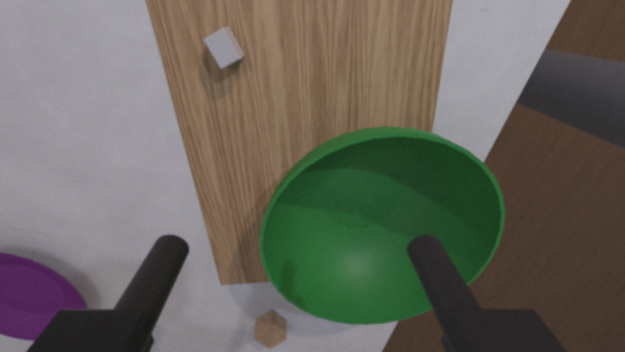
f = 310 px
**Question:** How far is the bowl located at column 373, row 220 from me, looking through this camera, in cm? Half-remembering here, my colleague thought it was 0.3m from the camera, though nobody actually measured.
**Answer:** Its depth is about 33.9 cm.

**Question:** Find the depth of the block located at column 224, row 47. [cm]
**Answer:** Its depth is about 22.9 cm.

